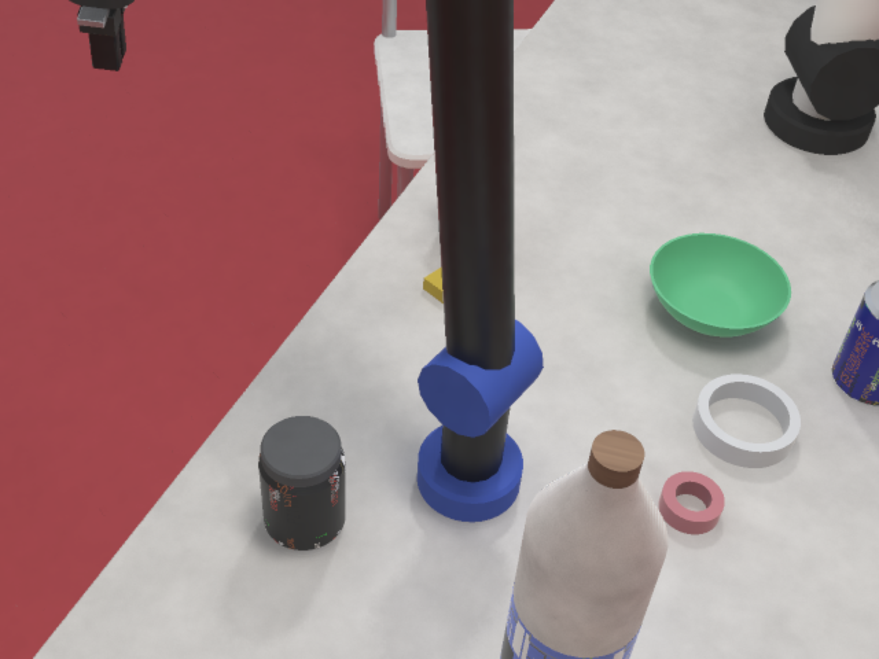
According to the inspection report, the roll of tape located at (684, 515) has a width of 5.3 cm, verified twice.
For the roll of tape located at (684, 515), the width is 5.3 cm.
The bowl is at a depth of 117.9 cm.
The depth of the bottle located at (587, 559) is 64.1 cm.
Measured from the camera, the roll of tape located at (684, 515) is 94.7 cm away.
